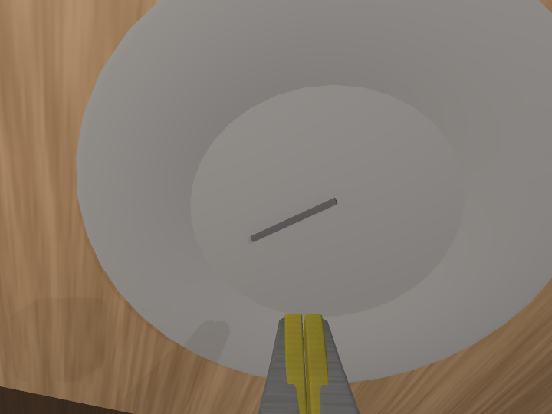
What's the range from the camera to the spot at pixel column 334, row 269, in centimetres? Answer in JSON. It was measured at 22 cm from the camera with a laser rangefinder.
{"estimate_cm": 22}

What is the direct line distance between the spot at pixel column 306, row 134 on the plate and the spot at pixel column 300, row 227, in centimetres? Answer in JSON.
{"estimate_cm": 5.5}

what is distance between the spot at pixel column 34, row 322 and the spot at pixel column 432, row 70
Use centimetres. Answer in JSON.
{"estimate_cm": 30.1}

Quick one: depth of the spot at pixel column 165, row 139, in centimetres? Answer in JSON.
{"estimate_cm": 17.4}

